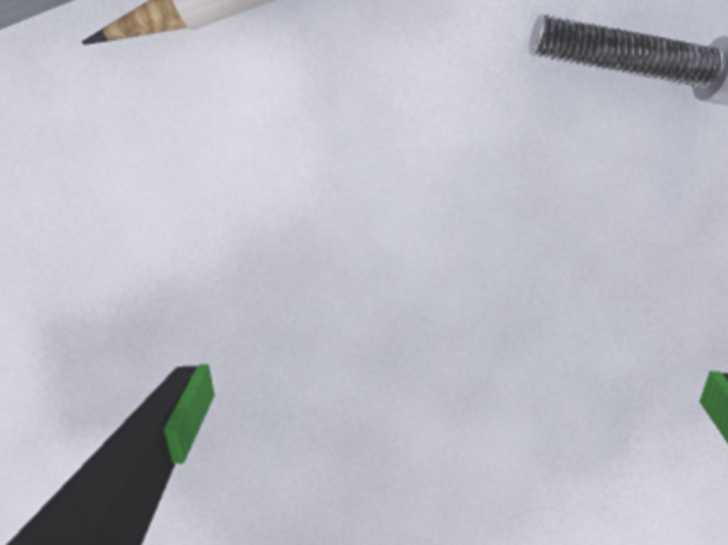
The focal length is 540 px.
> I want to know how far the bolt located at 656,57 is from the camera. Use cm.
9.8 cm
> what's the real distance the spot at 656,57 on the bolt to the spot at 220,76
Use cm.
8.5 cm
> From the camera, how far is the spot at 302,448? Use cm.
12.7 cm
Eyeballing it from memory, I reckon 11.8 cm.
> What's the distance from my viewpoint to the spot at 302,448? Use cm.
12.7 cm
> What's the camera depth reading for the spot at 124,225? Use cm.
11.8 cm
